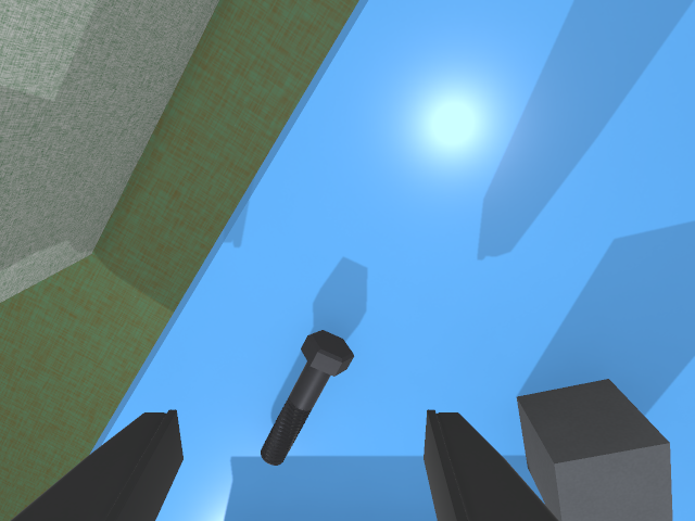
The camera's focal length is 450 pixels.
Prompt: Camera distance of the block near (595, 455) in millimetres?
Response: I'd estimate 109 millimeters.

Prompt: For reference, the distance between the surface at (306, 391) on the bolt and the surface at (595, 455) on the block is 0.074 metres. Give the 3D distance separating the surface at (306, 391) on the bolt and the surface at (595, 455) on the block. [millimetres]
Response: I get 74 millimeters.

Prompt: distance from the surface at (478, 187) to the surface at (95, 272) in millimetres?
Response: 1081 millimeters

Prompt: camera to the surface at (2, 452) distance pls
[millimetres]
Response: 1174 millimeters from the camera.

